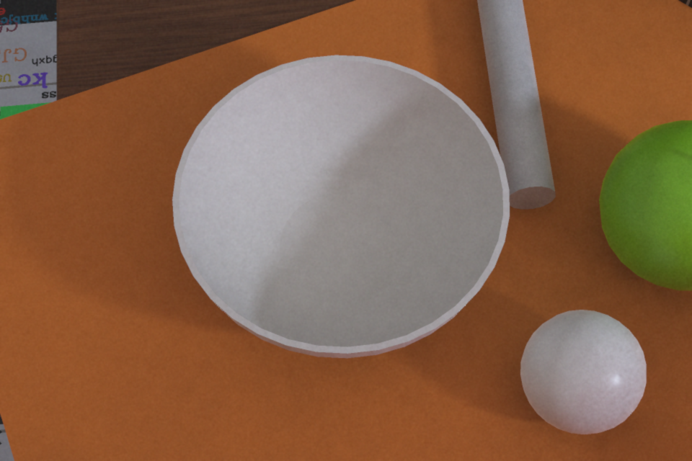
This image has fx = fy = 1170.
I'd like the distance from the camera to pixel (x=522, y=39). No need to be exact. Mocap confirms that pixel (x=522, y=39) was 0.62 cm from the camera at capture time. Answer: It looks closer to 0.62 meters, so I'd double-check that 0.62 cm.
